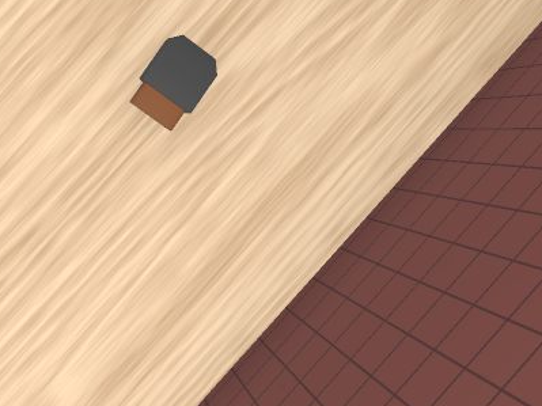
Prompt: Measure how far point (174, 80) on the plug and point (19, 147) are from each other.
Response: Just about 80 millimeters.

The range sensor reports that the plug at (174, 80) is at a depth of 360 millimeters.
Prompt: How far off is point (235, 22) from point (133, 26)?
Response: It comes to 50 millimeters.

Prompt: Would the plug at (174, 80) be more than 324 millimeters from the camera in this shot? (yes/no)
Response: Yes.

